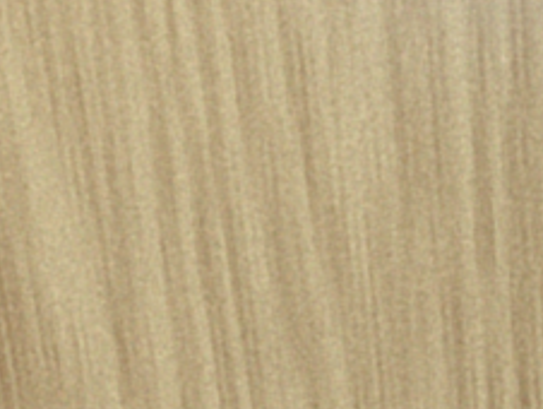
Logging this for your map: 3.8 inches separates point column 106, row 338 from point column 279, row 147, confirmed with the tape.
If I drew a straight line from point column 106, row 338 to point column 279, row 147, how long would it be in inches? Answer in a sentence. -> From point column 106, row 338 to point column 279, row 147 it is 3.8 inches.
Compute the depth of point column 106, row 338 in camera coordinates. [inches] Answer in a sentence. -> Point column 106, row 338 sits 16.5 inches from the camera.
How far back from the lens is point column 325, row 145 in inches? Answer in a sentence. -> In camera coordinates, point column 325, row 145 has a depth of 15.5 inches.
